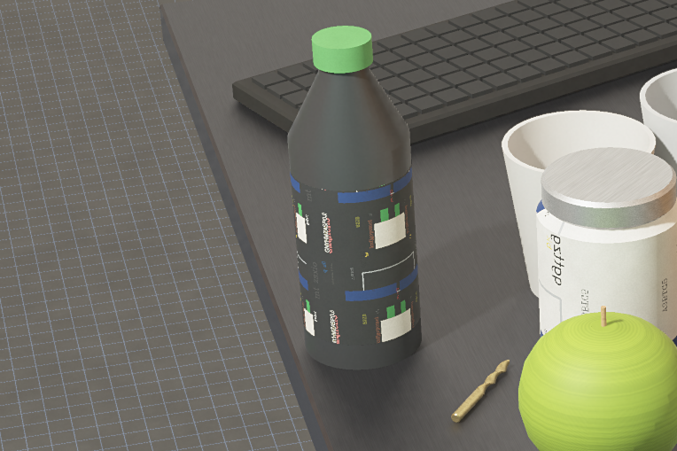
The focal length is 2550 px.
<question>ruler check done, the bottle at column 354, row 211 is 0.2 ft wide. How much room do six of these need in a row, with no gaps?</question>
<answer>1.2 ft</answer>
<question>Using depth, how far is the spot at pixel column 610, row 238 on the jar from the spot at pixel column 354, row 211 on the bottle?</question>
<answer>About 0.4 ft</answer>
